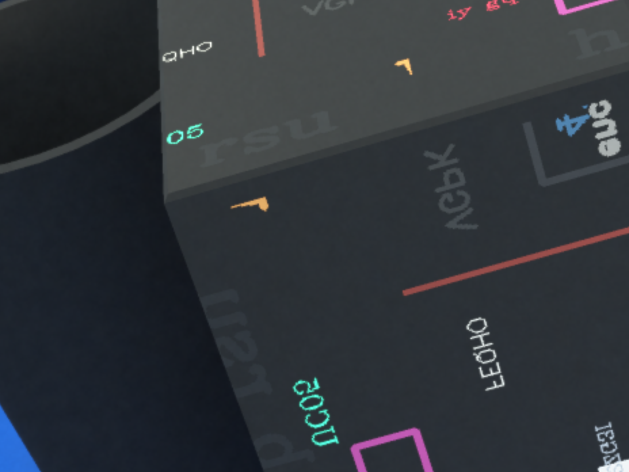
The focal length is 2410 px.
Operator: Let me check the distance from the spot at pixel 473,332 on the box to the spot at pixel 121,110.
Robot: around 14.5 cm
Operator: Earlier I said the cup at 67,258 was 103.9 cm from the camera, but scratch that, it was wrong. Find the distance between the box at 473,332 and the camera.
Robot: around 32.1 cm
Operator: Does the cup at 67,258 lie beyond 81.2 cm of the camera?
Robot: no
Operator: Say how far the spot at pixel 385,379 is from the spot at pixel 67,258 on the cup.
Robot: around 9.1 cm
